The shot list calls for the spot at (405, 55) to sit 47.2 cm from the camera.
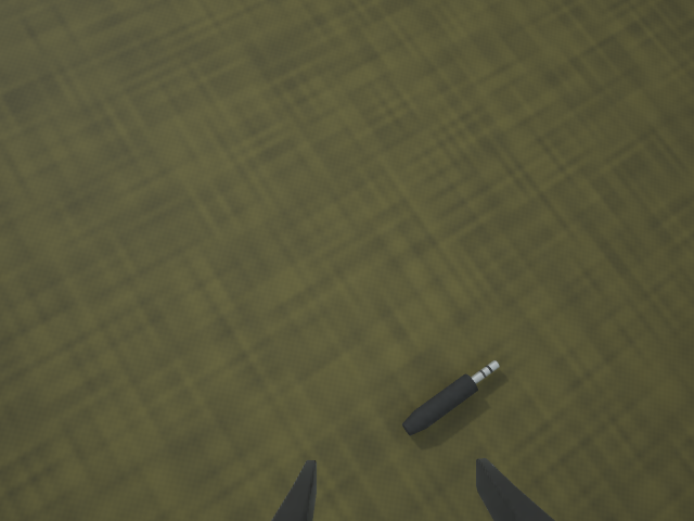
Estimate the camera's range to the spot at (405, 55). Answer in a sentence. I'd estimate 25.5 cm.
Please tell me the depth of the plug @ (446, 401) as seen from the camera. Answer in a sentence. I'd estimate 20.6 cm.
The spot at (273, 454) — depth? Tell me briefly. Approximately 20.2 cm.
